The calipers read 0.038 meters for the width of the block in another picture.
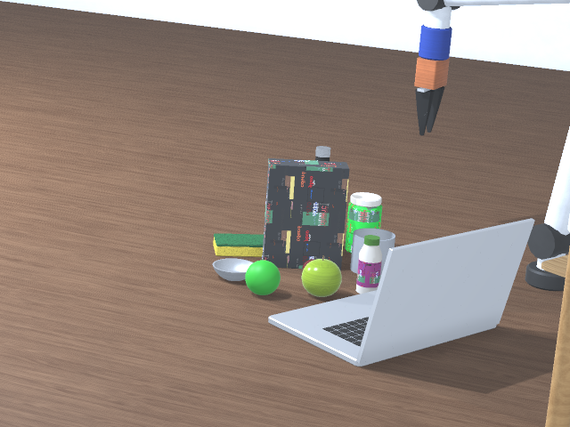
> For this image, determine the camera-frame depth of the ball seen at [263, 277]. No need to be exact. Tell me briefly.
It's roughly 2.4 meters from the lens.
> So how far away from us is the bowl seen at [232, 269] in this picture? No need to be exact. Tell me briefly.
About 2.6 meters from the camera.
